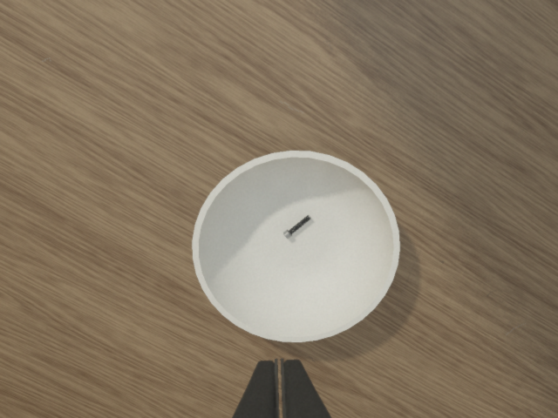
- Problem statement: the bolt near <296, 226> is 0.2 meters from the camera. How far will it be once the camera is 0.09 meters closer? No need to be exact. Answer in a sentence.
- It works out to 0.11 meters.
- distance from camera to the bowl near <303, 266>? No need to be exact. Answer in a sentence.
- That's 0.21 meters.
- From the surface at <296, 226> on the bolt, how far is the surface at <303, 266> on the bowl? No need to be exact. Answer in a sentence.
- I get 0.02 meters.
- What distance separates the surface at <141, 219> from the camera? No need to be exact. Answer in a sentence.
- It's 0.21 meters away.
